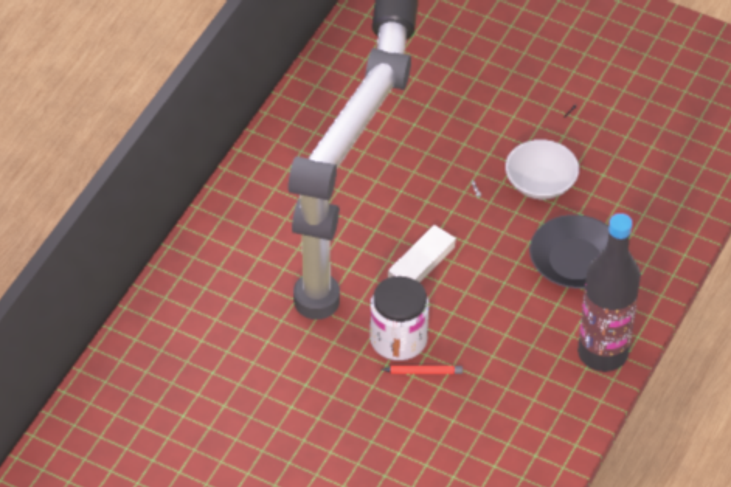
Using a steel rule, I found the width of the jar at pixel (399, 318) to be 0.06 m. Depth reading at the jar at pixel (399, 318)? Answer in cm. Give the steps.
Real span = 6.0 cm (from the question)
Opposite edges: (371, 317), (427, 317)
Span in pixels = 427 − 371 = 56 px
Focal length ≈ 2600 px
Distance = focal length × real span ÷ span in pixels = 2600 × 6.0 ÷ 56 = 278.6 cm
